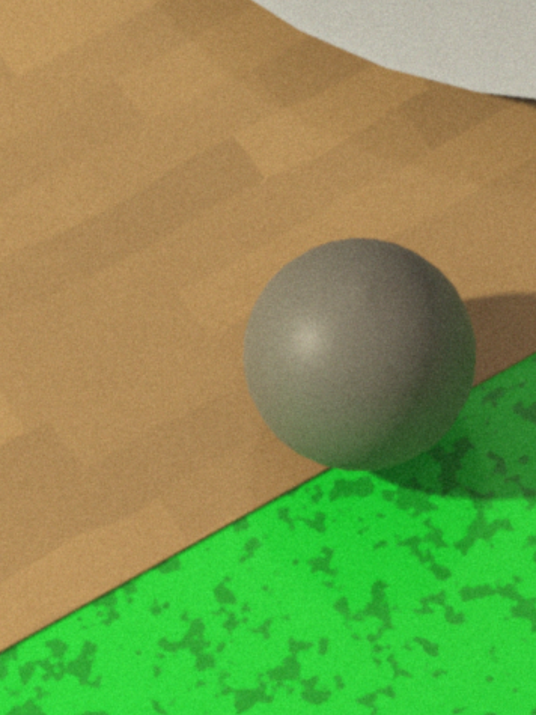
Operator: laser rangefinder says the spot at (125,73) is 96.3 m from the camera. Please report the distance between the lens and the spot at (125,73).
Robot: Roughly 96.3 centimeters. The 96.3 m figure must have the wrong number or unit.
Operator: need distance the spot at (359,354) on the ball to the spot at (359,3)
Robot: Estimated: 9.7 centimeters.
